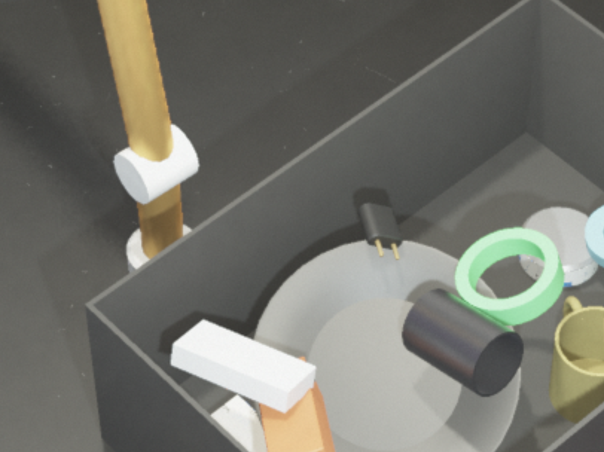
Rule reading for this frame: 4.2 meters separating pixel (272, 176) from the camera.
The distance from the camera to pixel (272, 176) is 4.2 meters.
